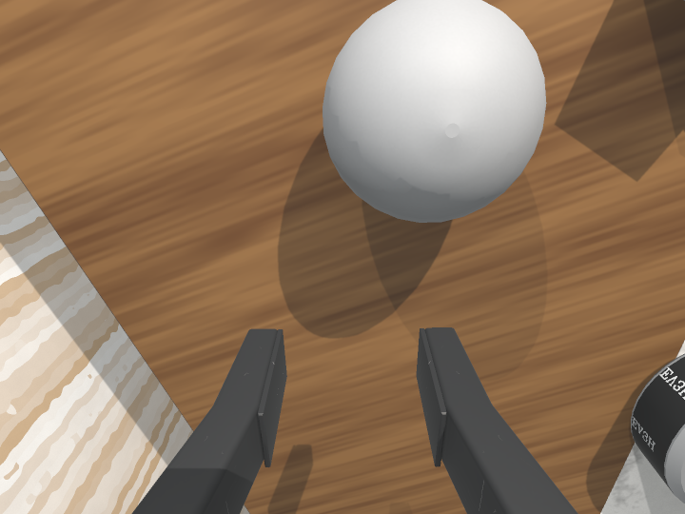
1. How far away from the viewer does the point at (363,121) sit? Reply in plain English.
It's roughly 0.11 m from the lens.
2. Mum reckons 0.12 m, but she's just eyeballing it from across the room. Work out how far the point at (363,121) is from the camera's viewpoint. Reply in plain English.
It's roughly 0.11 m from the lens.
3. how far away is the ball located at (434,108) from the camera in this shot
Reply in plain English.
I'd estimate 0.1 m.
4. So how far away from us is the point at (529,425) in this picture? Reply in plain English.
Approximately 0.23 m.
